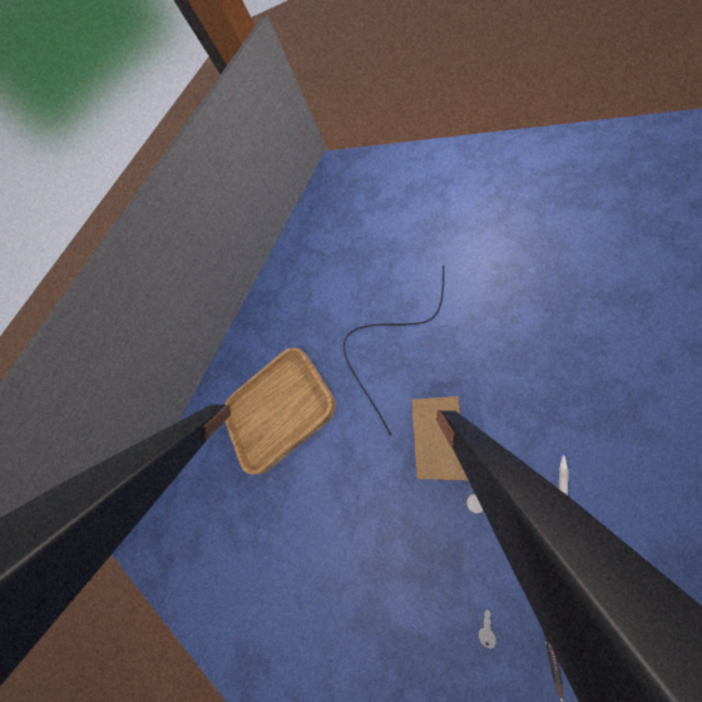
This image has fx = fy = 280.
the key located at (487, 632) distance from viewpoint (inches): 13.4
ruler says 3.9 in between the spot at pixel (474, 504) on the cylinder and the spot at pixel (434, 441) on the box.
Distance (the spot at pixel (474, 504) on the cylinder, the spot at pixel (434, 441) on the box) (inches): 3.9
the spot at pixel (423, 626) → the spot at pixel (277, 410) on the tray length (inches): 15.5
